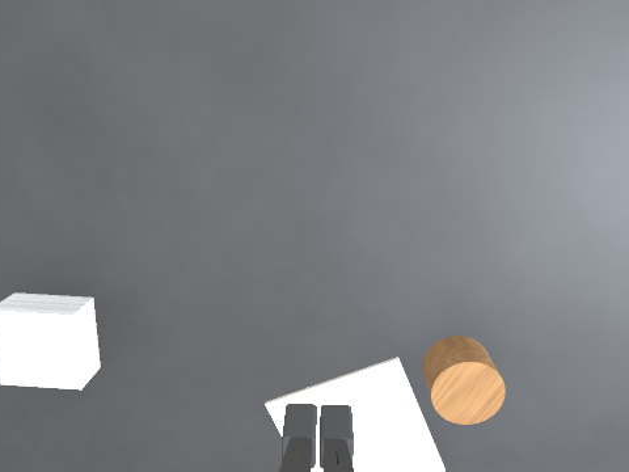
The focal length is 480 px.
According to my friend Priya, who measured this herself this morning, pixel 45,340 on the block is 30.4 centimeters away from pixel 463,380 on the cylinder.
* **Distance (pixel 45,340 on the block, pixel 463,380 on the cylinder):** 30.4 centimeters.
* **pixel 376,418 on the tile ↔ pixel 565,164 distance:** 24.2 centimeters.
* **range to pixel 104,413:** 40.5 centimeters.
